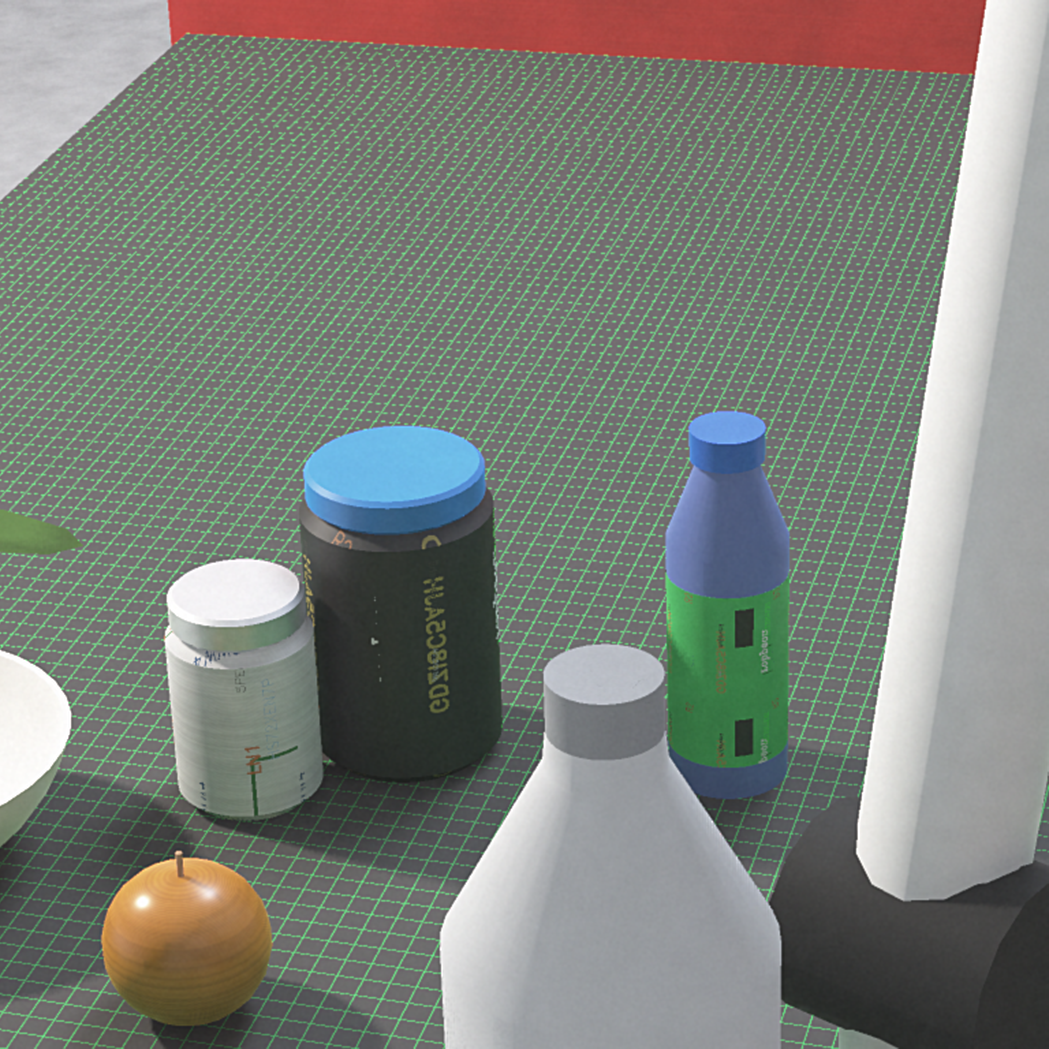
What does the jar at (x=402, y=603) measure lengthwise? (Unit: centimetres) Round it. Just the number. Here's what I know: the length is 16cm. 16
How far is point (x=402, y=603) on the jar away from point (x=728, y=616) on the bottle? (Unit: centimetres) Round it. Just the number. 14
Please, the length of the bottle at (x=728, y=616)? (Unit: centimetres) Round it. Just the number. 18
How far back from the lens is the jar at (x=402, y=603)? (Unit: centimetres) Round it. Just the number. 140
